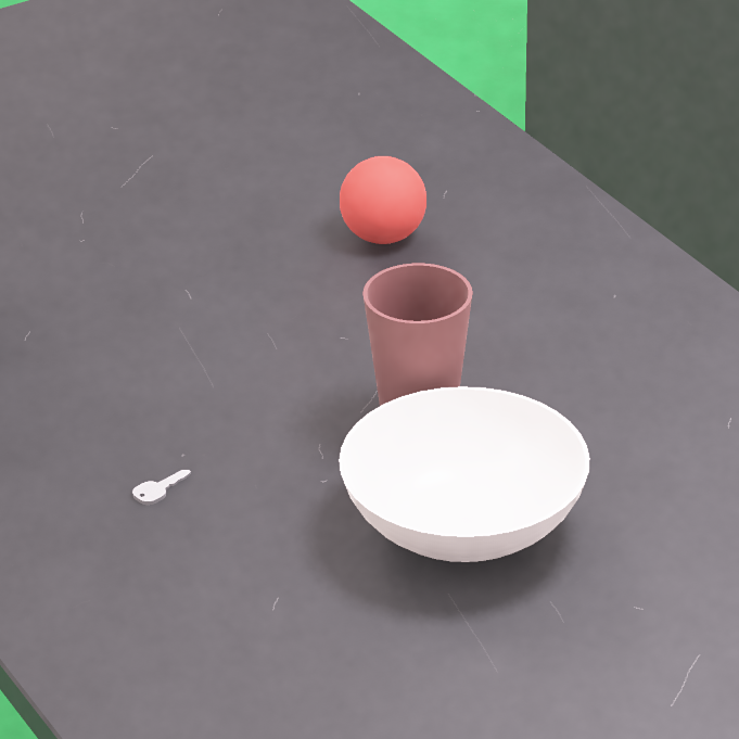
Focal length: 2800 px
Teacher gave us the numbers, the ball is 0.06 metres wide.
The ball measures 0.06 metres across.
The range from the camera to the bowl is 1.76 metres.
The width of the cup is 0.06 metres.
